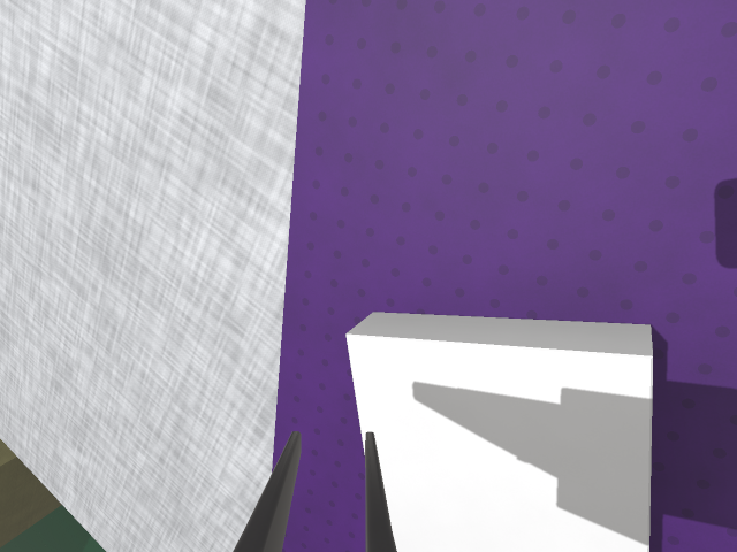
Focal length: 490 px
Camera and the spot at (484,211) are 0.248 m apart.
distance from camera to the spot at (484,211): 0.248 m
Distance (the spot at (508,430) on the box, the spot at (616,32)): 0.181 m
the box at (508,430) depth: 0.238 m
